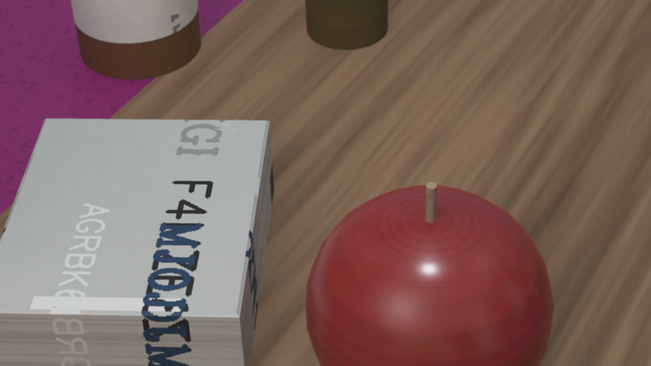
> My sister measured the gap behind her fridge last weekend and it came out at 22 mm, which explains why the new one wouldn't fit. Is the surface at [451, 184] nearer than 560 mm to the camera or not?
Yes.
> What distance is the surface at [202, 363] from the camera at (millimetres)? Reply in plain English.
340 mm, roughly.
